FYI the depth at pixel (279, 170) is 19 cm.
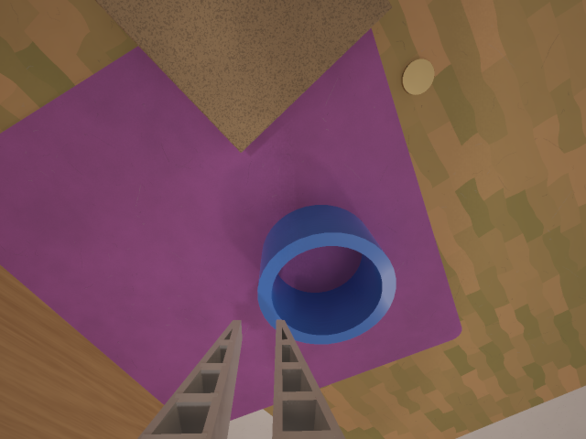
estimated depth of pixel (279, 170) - 19 cm
